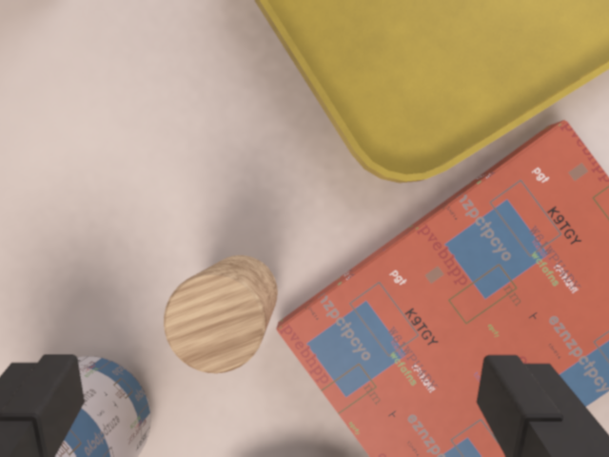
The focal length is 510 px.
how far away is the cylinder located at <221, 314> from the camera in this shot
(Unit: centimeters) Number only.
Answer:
19.3
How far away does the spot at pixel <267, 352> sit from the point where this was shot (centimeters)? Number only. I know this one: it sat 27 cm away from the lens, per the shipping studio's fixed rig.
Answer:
27
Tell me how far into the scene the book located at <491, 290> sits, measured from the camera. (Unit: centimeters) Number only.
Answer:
25
